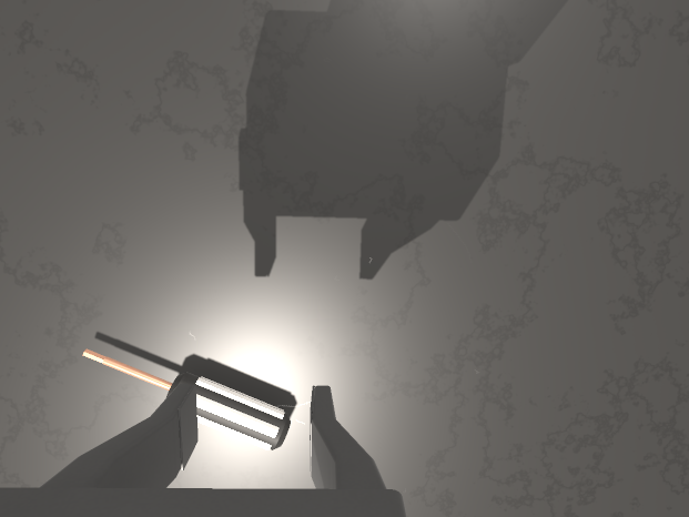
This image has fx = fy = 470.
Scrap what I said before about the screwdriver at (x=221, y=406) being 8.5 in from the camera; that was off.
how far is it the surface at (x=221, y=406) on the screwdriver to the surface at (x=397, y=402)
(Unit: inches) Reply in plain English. The 3D distance between the surface at (x=221, y=406) on the screwdriver and the surface at (x=397, y=402) comes to 3.5 in.
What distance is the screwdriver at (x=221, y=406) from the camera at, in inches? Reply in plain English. The z-distance from the camera to the screwdriver at (x=221, y=406) is 8.8 in.
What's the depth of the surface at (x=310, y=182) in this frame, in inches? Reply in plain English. The range from the camera to the surface at (x=310, y=182) is 8.9 in.
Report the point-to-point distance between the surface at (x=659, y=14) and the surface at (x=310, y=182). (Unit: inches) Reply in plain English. The surface at (x=659, y=14) and the surface at (x=310, y=182) are 7 in apart.
